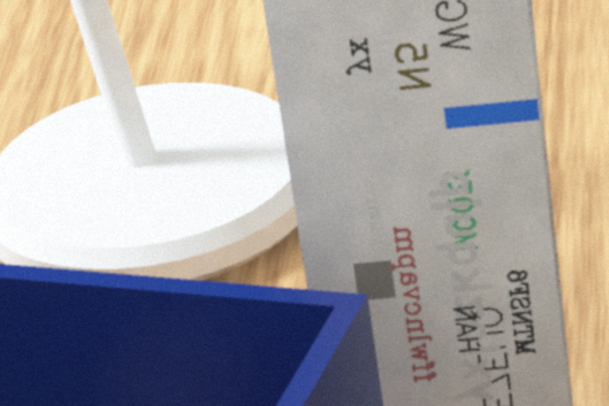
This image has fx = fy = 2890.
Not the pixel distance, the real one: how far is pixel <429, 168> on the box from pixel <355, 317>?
53 mm
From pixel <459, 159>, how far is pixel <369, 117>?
26 mm
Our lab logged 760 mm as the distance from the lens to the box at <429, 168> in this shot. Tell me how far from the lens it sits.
760 mm
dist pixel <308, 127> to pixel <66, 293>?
77 mm
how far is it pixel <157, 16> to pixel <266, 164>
169 mm
